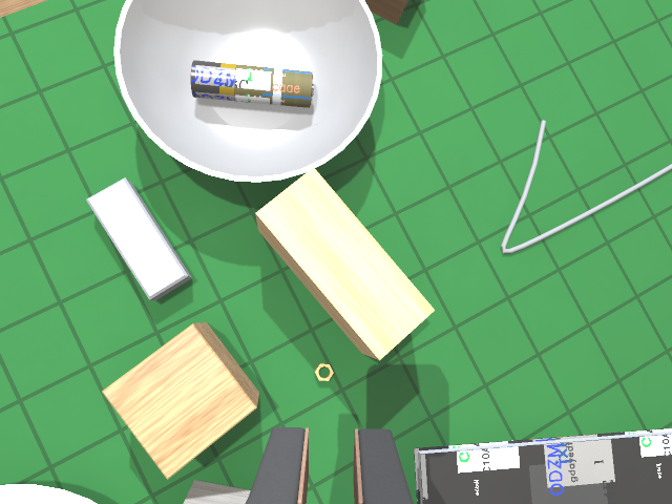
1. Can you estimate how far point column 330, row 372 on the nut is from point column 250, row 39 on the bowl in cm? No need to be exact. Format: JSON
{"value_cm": 21}
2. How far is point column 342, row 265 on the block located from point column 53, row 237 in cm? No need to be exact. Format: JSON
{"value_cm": 17}
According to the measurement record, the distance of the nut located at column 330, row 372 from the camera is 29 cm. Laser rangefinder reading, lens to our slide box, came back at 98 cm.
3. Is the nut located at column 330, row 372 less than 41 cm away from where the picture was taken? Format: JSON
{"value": true}
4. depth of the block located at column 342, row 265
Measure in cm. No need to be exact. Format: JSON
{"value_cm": 25}
